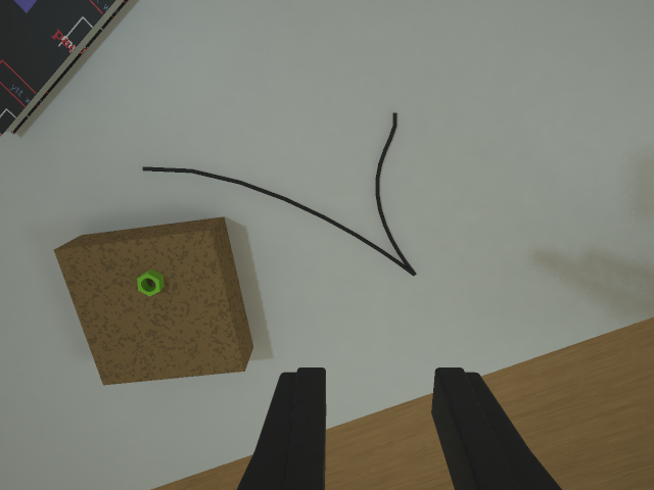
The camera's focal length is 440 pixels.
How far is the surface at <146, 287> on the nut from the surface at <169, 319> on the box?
~31mm
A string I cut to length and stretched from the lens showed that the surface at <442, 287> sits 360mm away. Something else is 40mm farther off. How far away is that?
400mm
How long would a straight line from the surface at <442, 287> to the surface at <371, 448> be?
~1090mm
